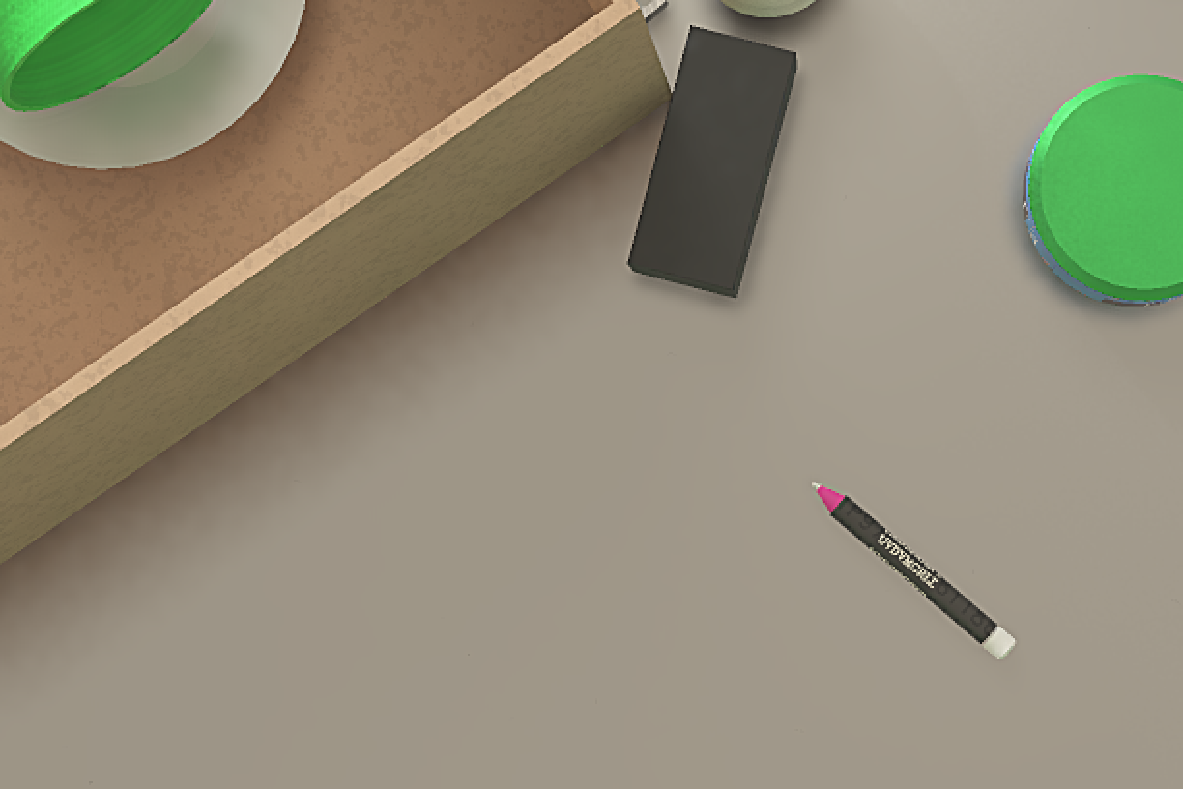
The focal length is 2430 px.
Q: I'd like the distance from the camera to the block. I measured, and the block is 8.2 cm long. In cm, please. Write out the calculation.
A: Physical span ≈ 8.2 cm (as stated)
Endpoints: (681, 284), (745, 39)
Apparent span = √((745 - 681)² + (284 - 39)²) = 253 px
Distance = focal length × physical span / apparent span = 2430 × 8.2 / 253 = 78.8 cm
